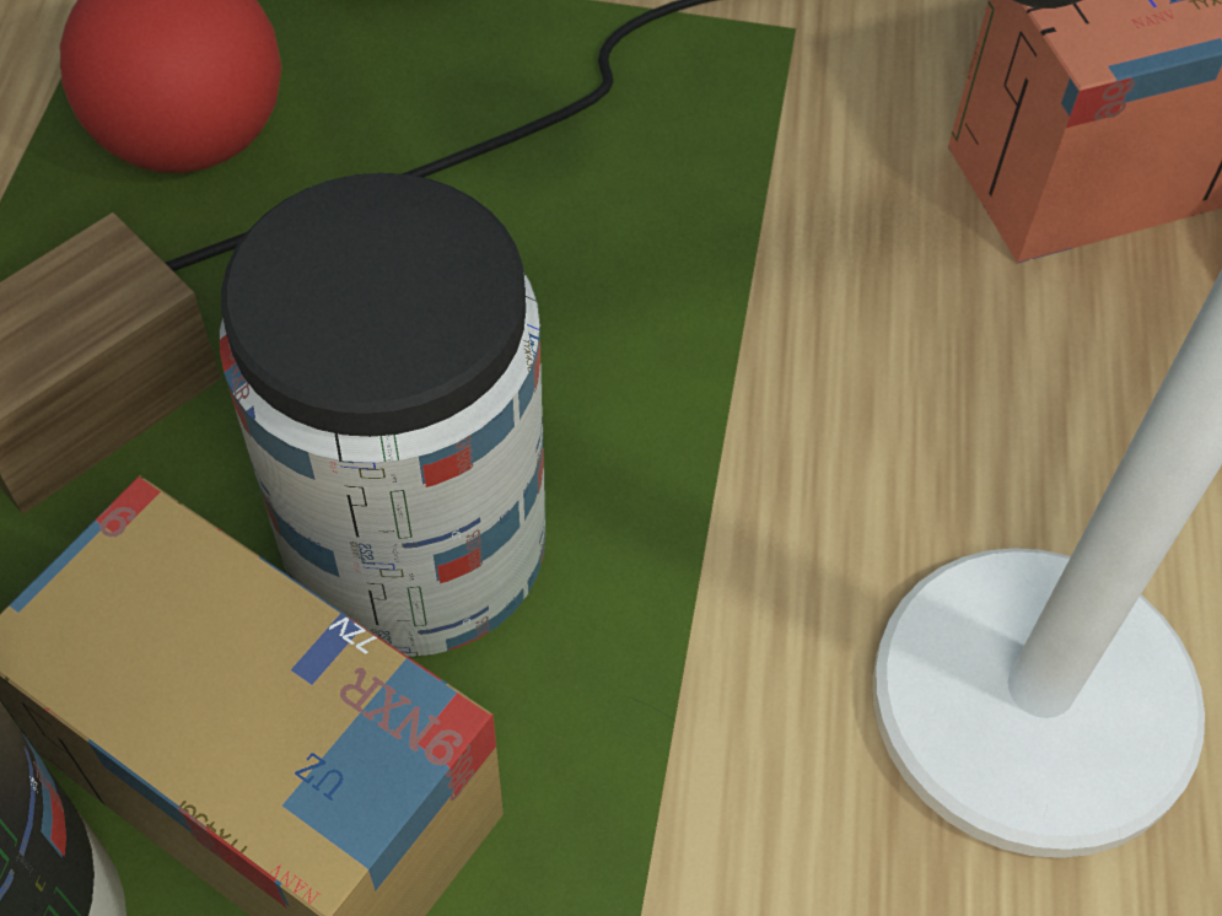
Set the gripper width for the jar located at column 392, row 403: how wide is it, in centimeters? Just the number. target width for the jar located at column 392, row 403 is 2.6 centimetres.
8.5
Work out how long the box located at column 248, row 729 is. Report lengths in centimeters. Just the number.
14.9
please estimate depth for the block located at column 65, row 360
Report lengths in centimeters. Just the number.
54.5
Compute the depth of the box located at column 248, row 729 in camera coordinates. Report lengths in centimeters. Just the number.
44.7
